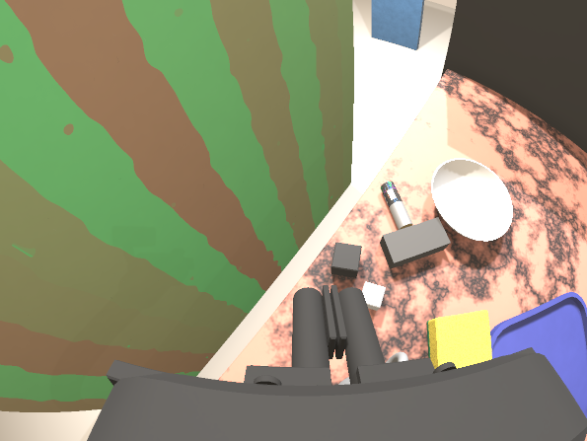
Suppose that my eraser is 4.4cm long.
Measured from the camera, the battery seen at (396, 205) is 32.9cm away.
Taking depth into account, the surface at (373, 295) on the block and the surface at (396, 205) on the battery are 12.5cm apart.
